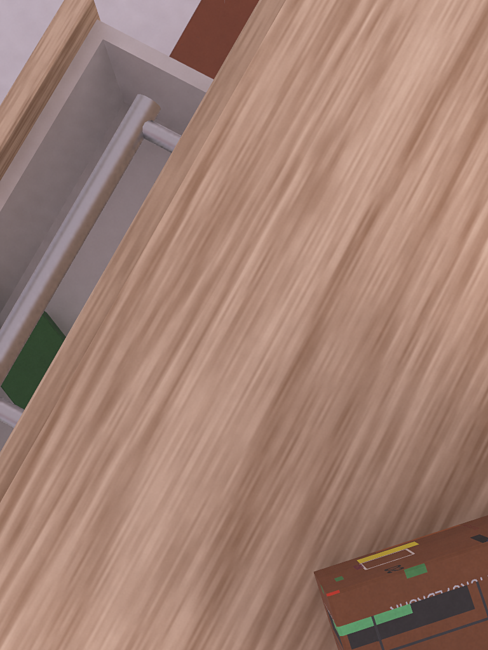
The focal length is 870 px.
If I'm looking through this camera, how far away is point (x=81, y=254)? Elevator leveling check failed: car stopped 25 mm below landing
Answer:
516 mm
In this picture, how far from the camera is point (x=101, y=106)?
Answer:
496 mm
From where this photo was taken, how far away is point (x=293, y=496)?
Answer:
258 mm
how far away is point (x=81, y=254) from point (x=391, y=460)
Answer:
304 mm
